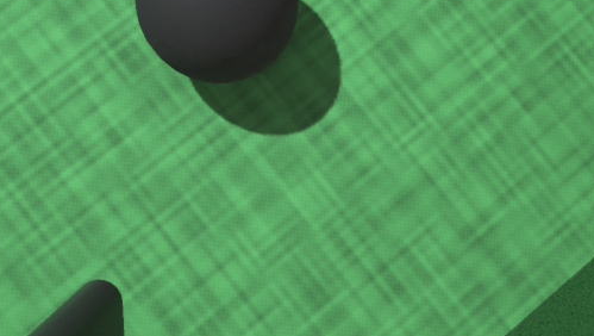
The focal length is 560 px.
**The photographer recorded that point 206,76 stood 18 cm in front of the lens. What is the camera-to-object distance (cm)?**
18 centimeters

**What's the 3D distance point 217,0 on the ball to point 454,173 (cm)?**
11.2 centimeters

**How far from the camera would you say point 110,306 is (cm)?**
9.8 centimeters

